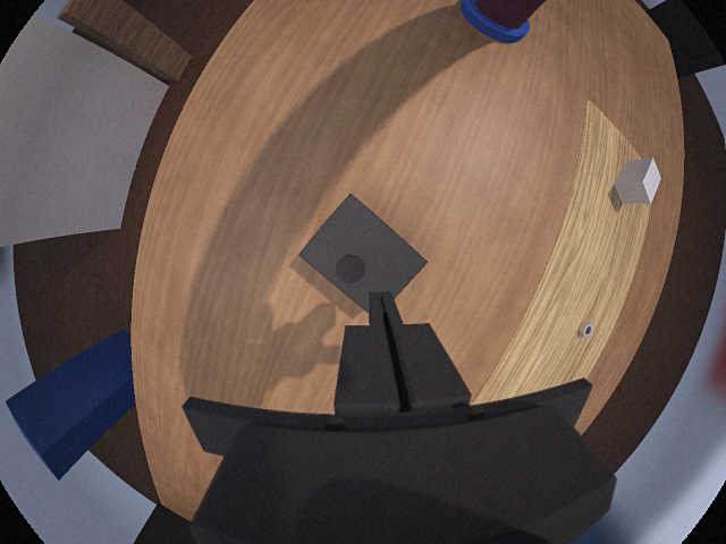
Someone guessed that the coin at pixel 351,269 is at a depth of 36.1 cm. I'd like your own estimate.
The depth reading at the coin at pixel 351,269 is 20.4 cm.
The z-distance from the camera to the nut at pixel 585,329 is 25.5 cm.
